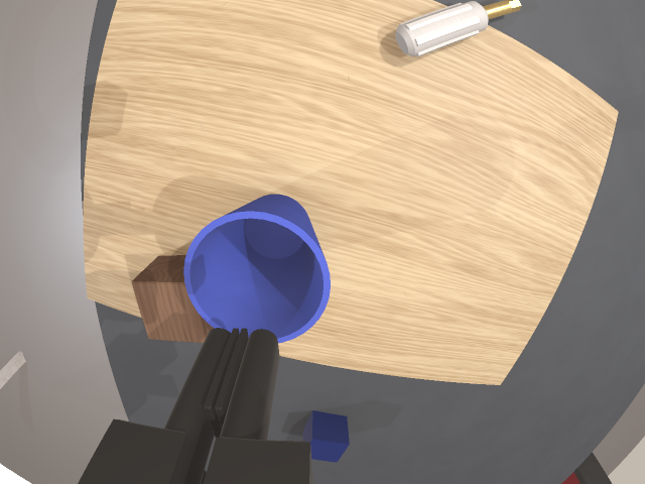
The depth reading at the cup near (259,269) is 201 millimeters.
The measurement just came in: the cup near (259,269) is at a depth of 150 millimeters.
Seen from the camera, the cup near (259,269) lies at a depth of 150 millimeters.
